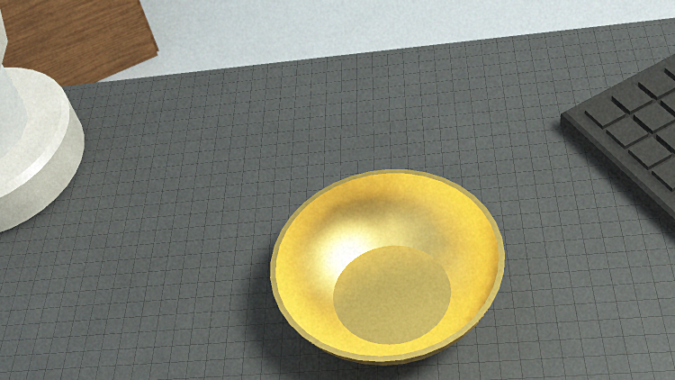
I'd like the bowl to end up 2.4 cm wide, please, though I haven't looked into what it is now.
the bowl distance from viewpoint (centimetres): 51.3
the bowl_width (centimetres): 11.9
